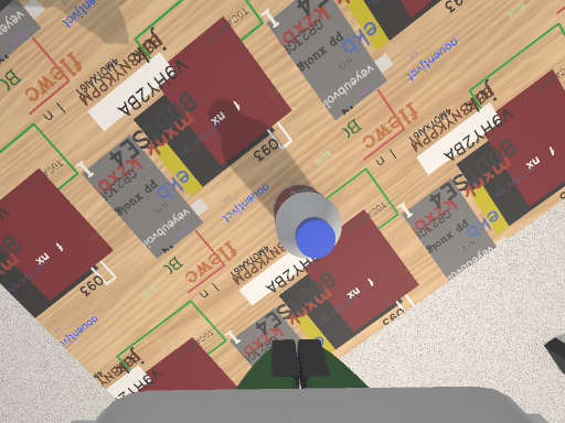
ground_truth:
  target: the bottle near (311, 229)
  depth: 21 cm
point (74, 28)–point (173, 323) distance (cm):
30
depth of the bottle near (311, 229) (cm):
21
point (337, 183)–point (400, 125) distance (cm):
8
